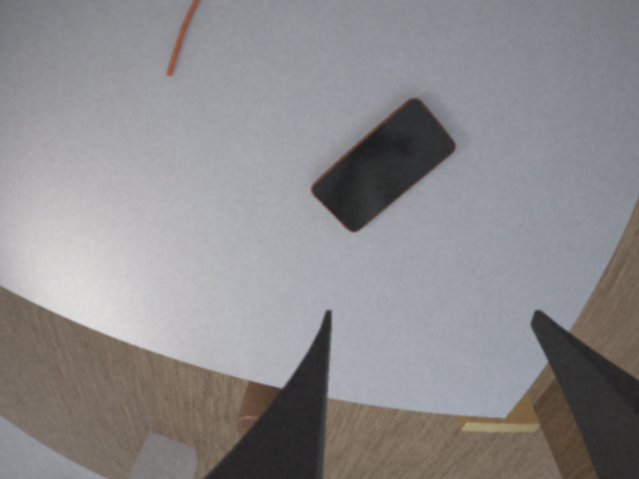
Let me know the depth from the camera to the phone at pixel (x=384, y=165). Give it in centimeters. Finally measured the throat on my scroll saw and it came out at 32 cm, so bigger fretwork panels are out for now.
I'd estimate 31.5 cm.

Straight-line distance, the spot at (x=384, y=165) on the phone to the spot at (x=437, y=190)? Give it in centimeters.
About 6.2 cm, straight-line.

